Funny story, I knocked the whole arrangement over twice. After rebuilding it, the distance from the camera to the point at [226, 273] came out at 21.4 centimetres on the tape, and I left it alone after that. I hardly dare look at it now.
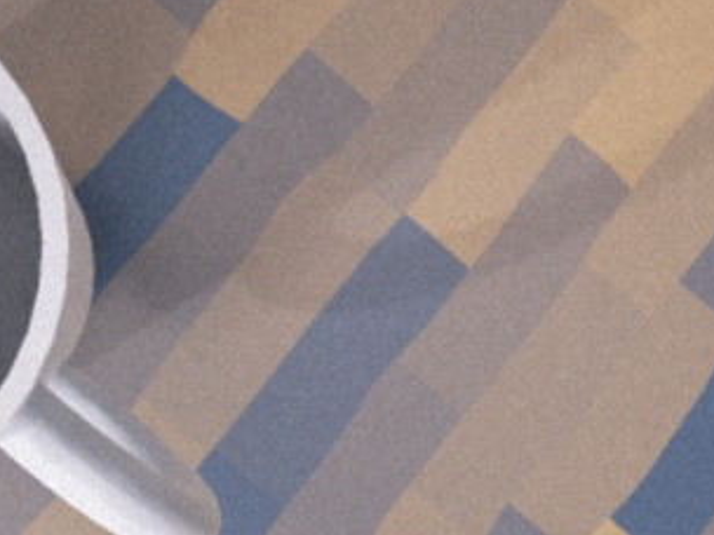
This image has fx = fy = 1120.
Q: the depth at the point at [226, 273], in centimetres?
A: 21.4 centimetres
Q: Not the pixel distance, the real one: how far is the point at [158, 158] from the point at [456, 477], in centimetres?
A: approximately 8.5 centimetres
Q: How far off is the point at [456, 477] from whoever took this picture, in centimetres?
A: approximately 22.2 centimetres
